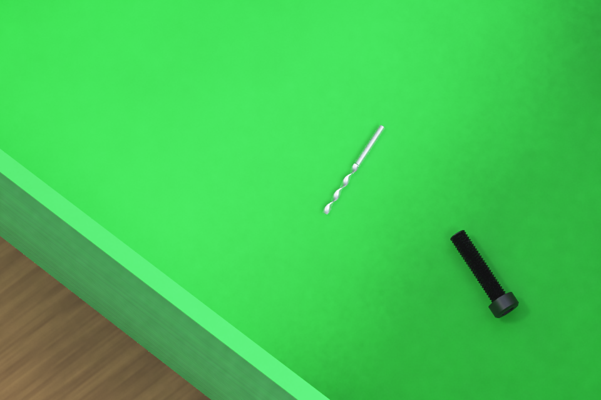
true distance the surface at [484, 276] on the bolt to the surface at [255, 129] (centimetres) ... 12.7
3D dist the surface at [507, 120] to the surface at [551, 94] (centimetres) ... 2.4
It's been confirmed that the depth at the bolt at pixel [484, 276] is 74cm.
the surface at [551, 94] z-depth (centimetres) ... 77.3
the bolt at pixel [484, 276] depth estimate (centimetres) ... 74
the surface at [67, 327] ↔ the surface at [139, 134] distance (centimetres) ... 9.5
